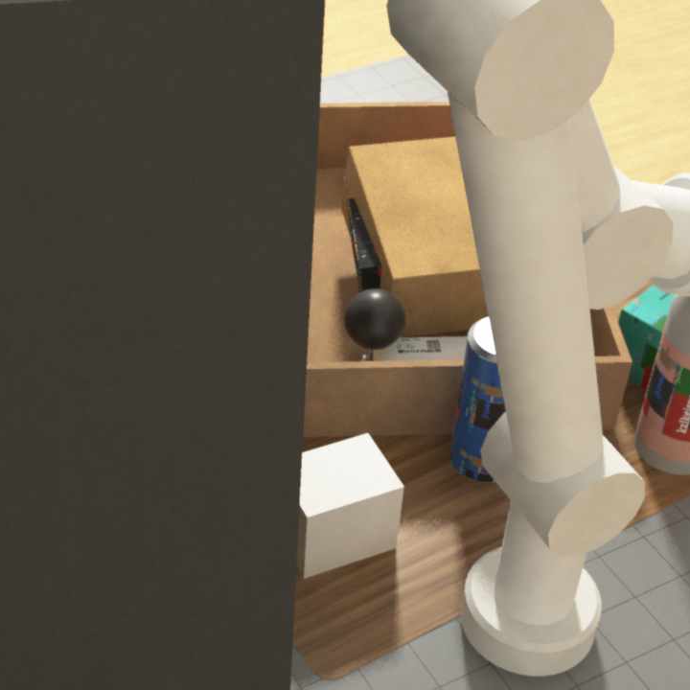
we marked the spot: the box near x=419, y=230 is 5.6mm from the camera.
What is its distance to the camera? That 5.6mm doesn't fit this picture. I'd estimate 1166mm.
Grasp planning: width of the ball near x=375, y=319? Around 48mm across.
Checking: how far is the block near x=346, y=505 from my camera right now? The block near x=346, y=505 sits about 989mm away.
